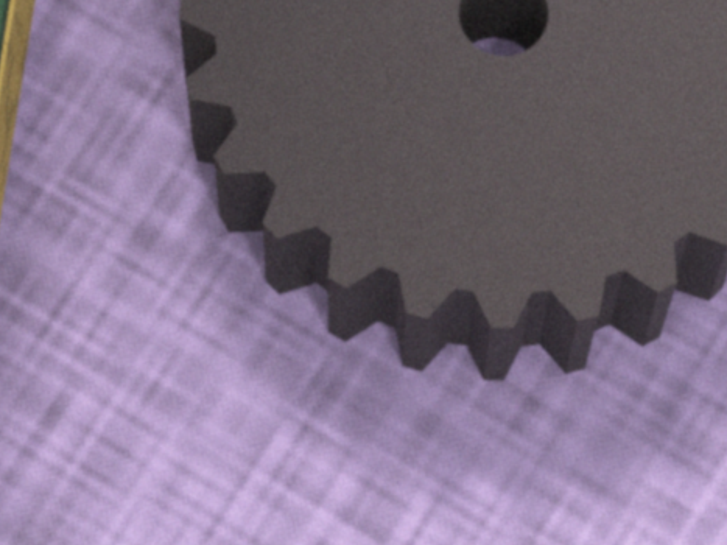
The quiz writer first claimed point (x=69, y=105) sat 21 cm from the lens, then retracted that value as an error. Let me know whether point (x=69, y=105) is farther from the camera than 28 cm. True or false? True.
